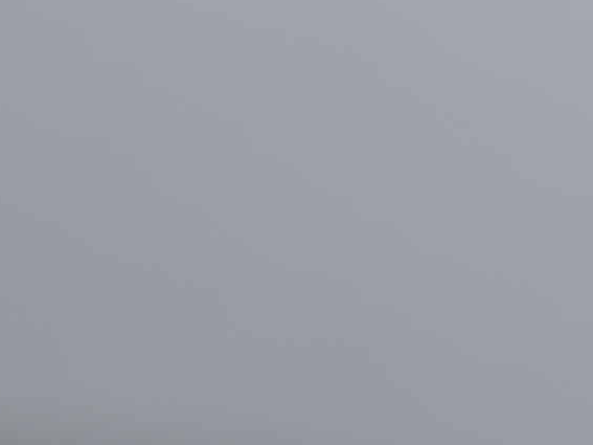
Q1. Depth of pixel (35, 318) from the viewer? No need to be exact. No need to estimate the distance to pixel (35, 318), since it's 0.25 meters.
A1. 0.25 meters.

